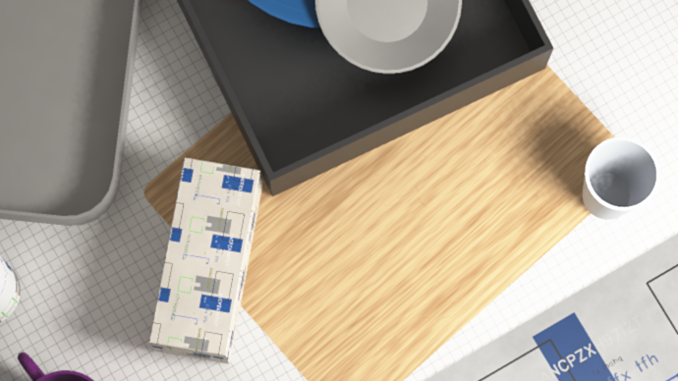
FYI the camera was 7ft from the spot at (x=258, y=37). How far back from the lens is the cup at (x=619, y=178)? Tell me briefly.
That's 6.9ft.
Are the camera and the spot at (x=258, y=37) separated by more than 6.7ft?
Yes.
